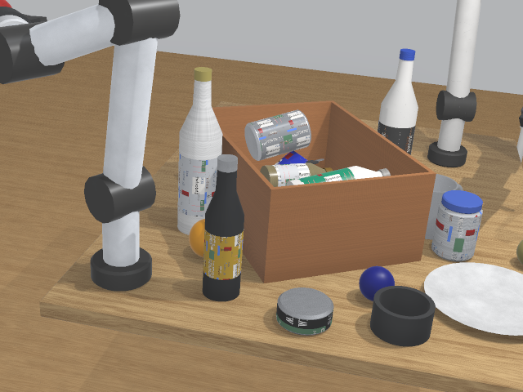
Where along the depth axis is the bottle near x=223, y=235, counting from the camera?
Approximately 112.3 cm
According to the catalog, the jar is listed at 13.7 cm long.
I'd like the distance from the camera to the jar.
Approximately 141 cm
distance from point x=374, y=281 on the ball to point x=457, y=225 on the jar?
Approximately 24.6 cm
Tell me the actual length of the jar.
13.7 cm
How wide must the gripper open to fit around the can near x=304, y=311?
Approximately 9 cm
